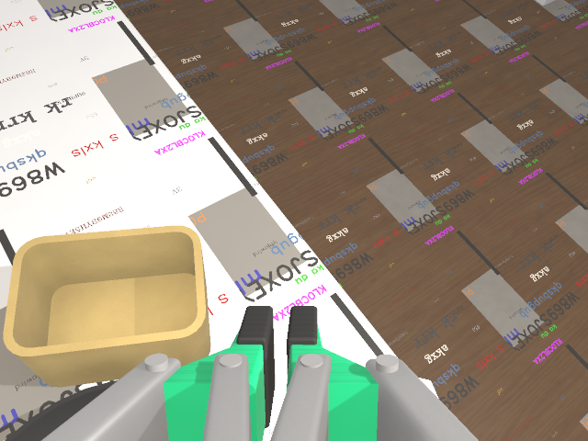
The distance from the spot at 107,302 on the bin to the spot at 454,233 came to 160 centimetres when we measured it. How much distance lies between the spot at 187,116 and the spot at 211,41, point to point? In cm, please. 183 centimetres
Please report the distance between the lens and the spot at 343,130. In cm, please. It's 216 centimetres away.
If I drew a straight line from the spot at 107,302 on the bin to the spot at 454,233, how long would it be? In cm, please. I get 160 centimetres.
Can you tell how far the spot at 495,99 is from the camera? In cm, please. The depth is 235 centimetres.
